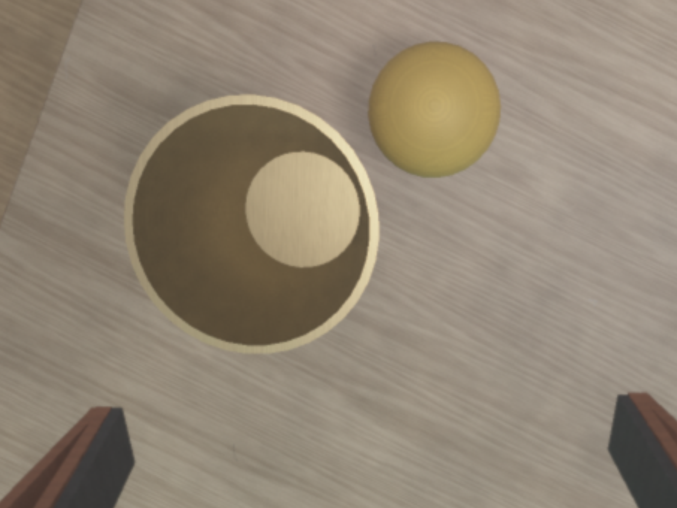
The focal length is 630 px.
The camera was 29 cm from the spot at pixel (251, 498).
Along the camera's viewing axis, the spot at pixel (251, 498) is 29 cm out.
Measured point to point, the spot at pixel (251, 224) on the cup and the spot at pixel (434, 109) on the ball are 9.7 cm apart.
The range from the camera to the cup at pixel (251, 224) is 26.9 cm.
